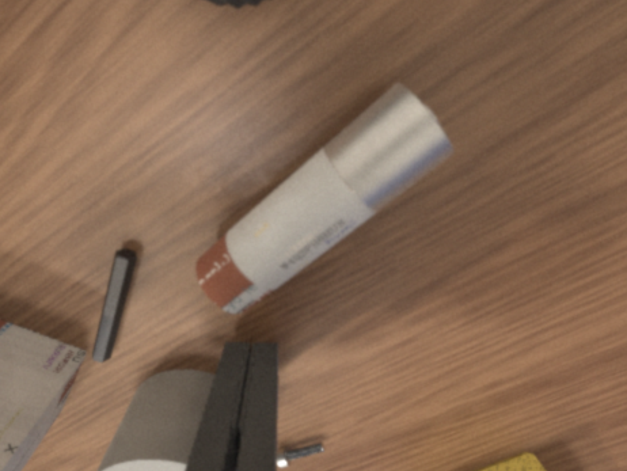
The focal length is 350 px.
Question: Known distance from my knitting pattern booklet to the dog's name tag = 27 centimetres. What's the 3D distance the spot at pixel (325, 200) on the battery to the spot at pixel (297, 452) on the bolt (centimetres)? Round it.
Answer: About 13 centimetres.

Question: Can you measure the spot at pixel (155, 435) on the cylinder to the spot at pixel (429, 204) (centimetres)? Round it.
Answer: About 11 centimetres.

